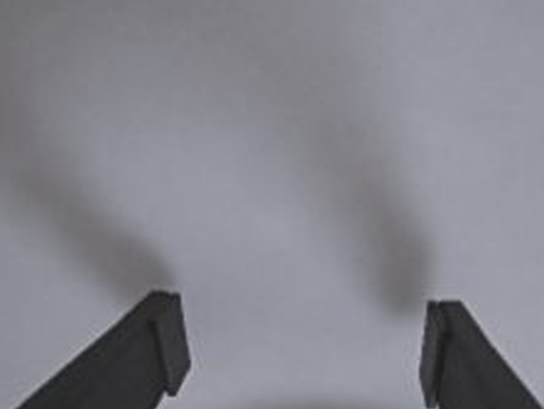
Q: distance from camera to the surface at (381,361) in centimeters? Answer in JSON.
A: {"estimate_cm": 11.9}
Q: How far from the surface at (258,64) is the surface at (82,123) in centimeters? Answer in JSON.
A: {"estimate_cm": 4.6}
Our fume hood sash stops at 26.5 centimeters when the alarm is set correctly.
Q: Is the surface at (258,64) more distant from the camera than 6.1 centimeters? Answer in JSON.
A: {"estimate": true}
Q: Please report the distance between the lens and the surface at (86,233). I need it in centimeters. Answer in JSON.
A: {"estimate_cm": 11.1}
